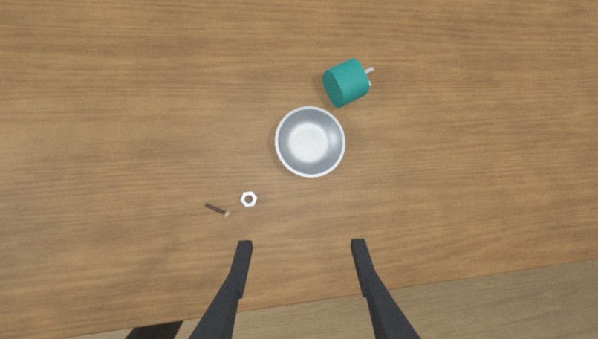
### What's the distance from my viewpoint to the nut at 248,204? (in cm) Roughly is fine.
31

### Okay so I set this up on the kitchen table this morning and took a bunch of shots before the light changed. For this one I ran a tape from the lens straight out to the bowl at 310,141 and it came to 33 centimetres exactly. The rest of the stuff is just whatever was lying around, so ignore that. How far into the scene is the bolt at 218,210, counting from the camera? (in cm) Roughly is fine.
30

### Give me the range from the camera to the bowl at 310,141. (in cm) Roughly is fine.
33

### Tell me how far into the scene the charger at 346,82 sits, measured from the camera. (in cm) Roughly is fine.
30

